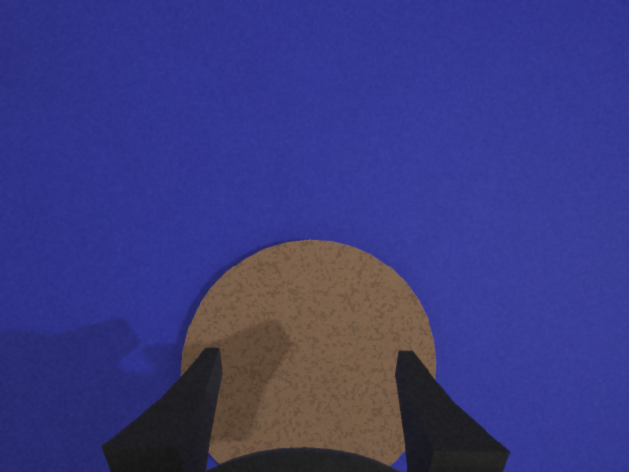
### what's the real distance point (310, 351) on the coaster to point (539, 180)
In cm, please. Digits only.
12.4

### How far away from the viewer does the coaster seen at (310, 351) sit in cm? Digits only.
18.9

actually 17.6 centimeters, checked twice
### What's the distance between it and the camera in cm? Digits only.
17.6

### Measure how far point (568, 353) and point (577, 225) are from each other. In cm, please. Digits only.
5.3

